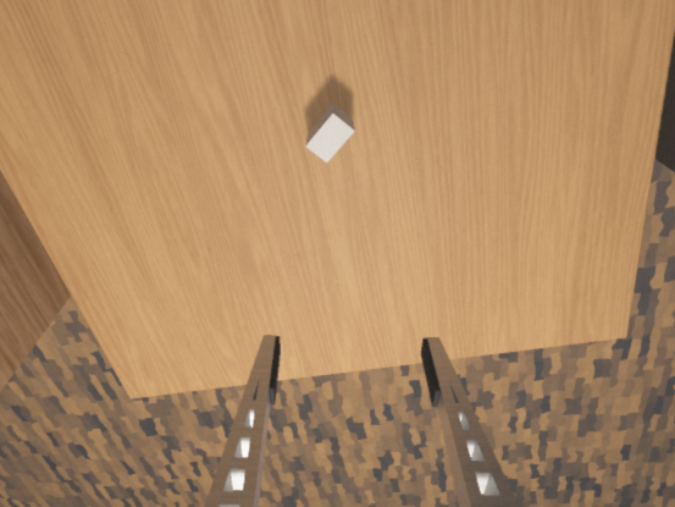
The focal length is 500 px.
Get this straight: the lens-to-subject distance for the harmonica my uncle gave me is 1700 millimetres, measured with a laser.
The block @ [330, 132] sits 383 millimetres from the camera.
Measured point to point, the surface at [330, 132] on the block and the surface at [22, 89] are 254 millimetres apart.
